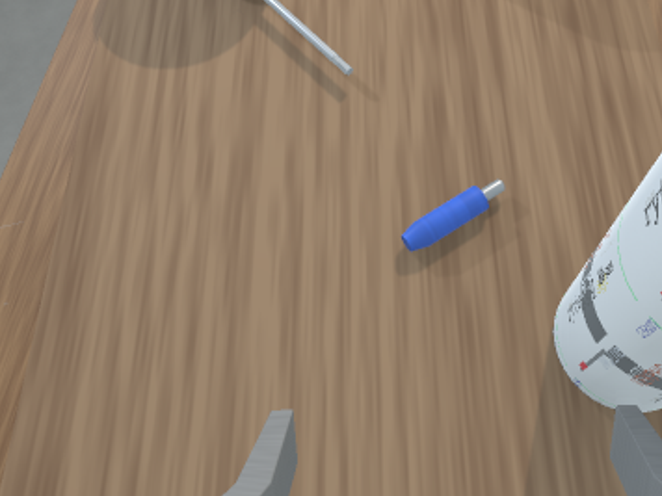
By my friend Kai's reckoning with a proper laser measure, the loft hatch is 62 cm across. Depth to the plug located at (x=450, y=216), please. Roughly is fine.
22 cm
